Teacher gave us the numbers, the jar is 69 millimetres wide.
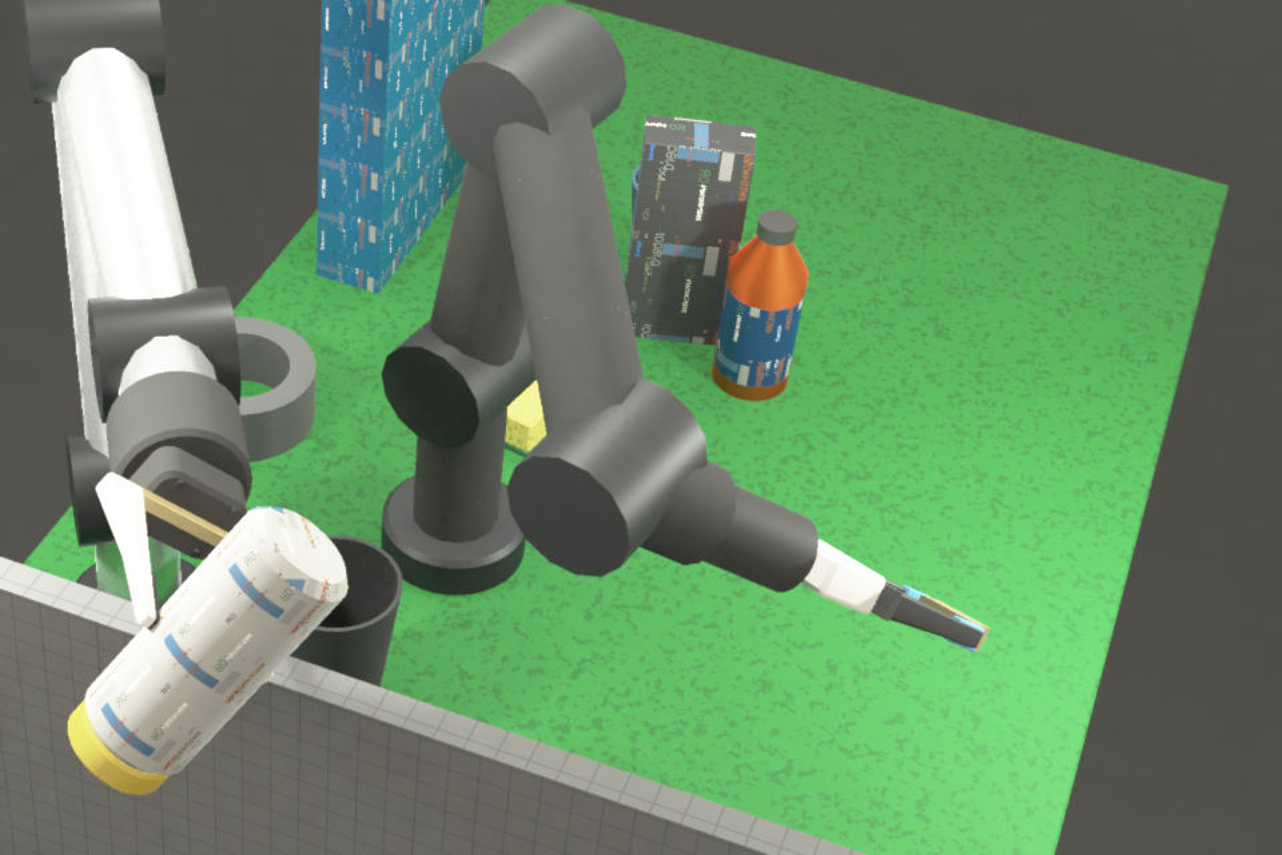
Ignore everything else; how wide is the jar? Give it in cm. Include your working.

Physical size ≈ 6.9 cm (from the question)
Answer: 6.9 cm
